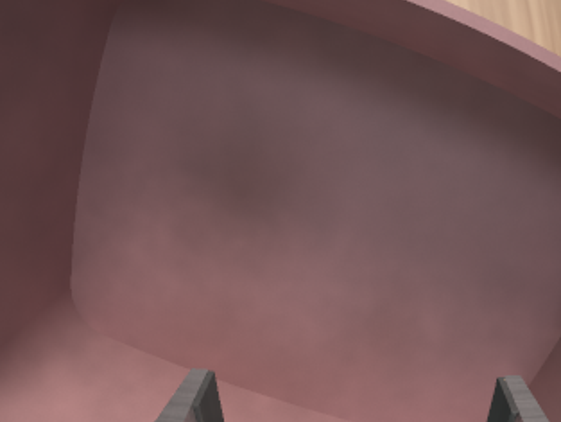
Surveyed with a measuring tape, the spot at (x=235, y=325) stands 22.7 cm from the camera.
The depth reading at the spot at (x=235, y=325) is 22.7 cm.
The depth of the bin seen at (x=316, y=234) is 20.5 cm.
